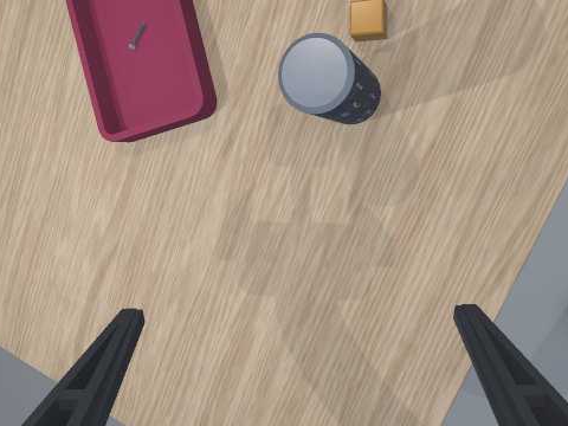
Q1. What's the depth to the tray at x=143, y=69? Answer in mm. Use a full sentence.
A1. The tray at x=143, y=69 has a depth from the camera of 520mm.

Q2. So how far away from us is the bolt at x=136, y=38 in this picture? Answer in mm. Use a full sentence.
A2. The camera sees the bolt at x=136, y=38 at a depth of 514mm.

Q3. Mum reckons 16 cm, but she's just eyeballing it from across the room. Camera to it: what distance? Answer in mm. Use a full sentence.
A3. Measured from the camera, the bolt at x=136, y=38 is 514mm away.

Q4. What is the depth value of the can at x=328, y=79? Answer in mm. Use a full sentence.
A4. Seen from the camera, the can at x=328, y=79 lies at a depth of 328mm.

